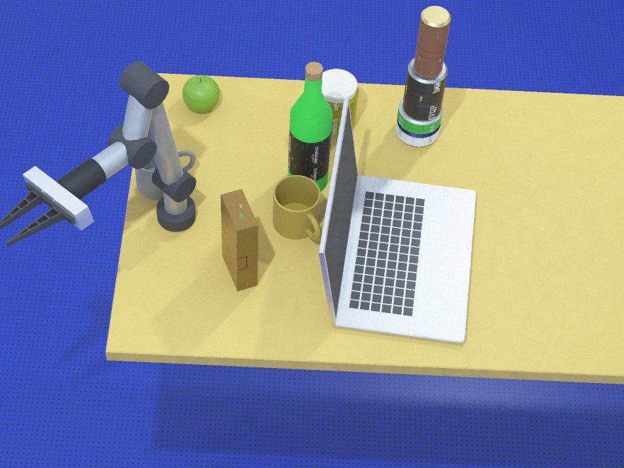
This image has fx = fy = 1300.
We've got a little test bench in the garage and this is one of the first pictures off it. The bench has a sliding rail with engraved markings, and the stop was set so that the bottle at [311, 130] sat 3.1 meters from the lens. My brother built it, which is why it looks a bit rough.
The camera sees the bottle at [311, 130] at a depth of 3.1 meters.
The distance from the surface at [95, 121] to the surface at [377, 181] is 1.76 meters.
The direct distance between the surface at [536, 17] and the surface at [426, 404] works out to 1.85 meters.
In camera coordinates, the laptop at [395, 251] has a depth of 3.18 meters.
